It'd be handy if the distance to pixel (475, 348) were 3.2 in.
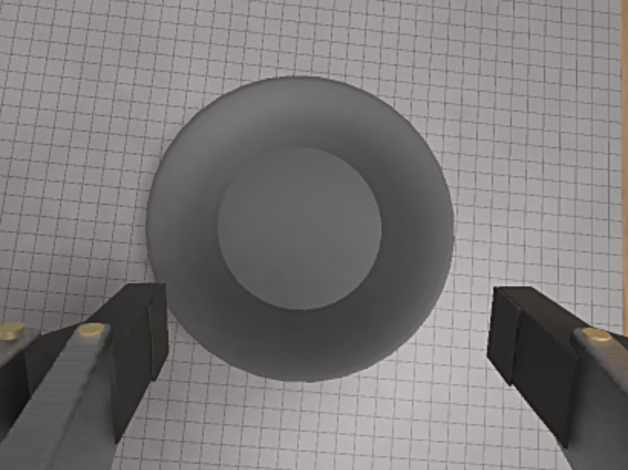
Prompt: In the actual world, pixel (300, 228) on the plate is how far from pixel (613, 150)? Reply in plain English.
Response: The distance from pixel (300, 228) on the plate to pixel (613, 150) is 6.6 in.

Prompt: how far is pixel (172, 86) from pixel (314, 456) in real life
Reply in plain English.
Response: The vector from pixel (314, 456) to pixel (172, 86) has a length of 7.4 in.

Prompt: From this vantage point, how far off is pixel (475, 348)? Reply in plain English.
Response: The distance from the camera to pixel (475, 348) is 10.2 in.

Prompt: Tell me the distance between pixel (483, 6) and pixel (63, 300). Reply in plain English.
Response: Measured point to point, pixel (483, 6) and pixel (63, 300) are 10.2 in apart.

